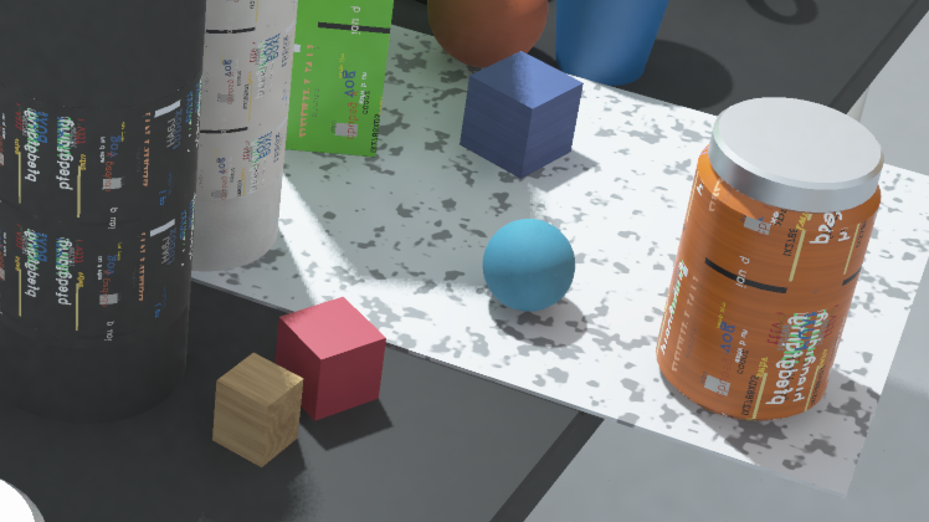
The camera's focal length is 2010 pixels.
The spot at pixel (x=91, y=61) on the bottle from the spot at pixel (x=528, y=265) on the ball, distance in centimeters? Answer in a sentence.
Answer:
The straight-line distance between the spot at pixel (x=91, y=61) on the bottle and the spot at pixel (x=528, y=265) on the ball is 25.3 cm.
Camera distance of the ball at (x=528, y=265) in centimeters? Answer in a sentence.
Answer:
The distance between the lens and the ball at (x=528, y=265) is 91 cm.
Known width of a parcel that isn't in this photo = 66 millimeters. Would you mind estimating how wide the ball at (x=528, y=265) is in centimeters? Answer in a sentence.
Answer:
The width across the ball at (x=528, y=265) works out to 4.1 cm.
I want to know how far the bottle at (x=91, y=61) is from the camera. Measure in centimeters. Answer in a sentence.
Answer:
In camera coordinates, the bottle at (x=91, y=61) has a depth of 75 cm.
